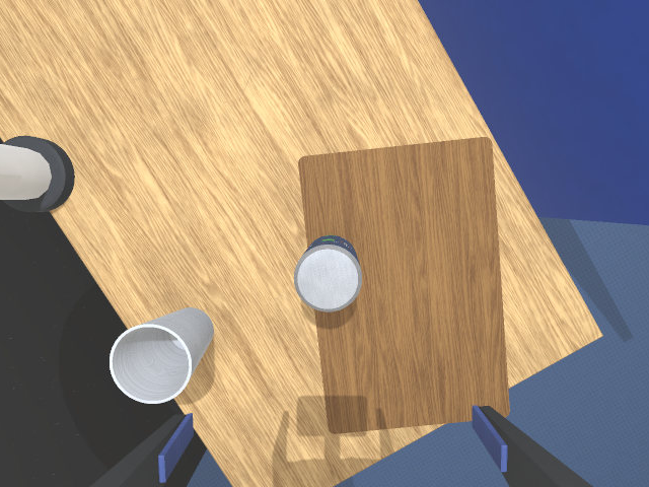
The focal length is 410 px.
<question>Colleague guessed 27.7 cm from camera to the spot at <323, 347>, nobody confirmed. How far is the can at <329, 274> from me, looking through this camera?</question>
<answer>39.3 cm</answer>
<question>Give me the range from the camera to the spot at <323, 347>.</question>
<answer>52.6 cm</answer>
